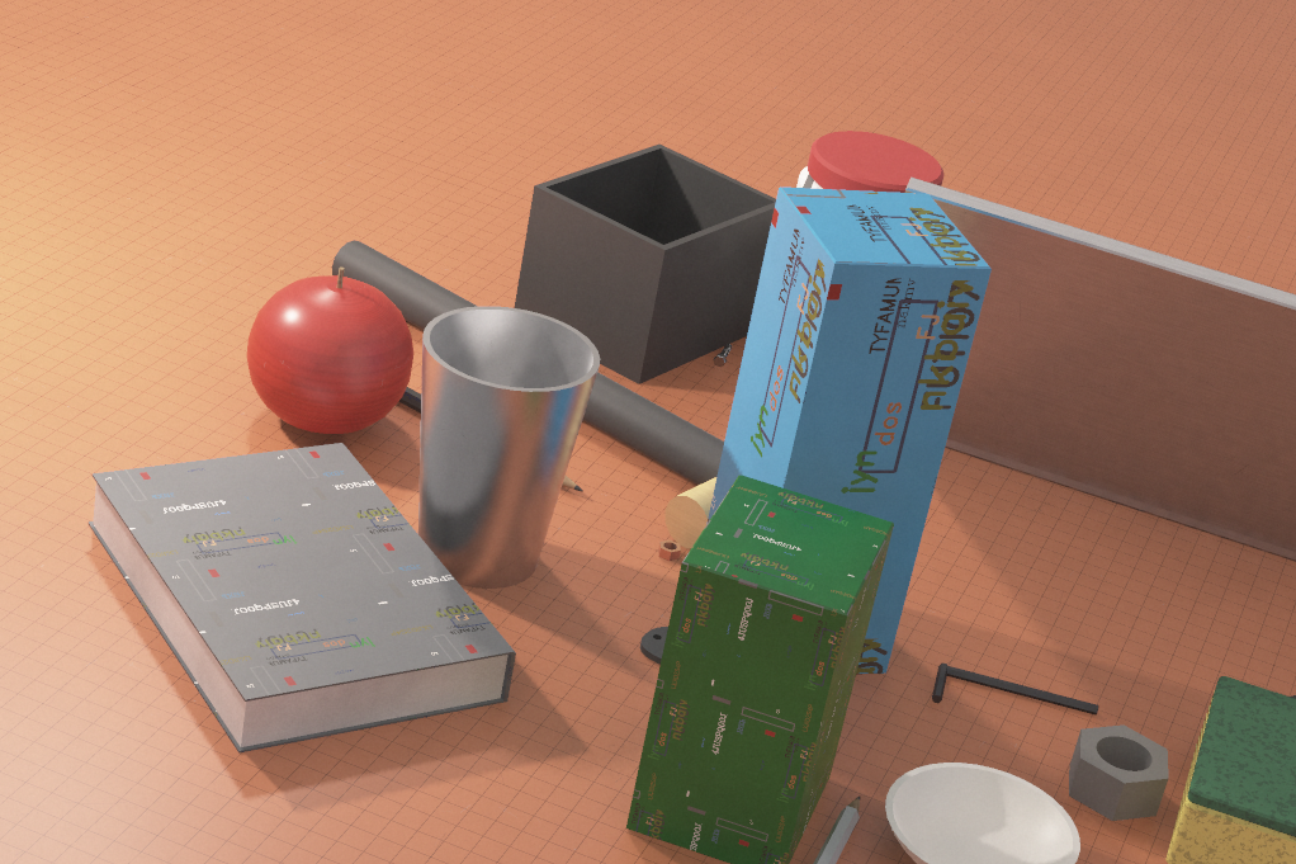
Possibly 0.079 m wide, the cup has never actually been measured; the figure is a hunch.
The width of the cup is 0.067 m.
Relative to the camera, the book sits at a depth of 1.075 m.
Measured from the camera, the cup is 1.108 m away.
